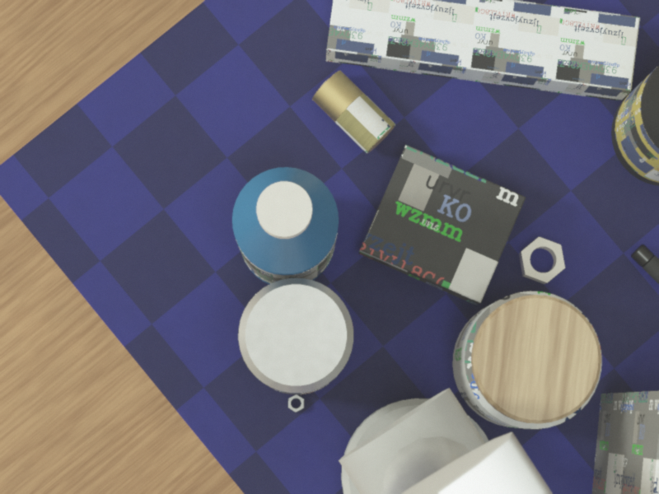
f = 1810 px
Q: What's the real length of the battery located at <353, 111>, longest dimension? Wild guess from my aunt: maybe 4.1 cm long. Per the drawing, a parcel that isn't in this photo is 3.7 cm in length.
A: 5.2 cm.
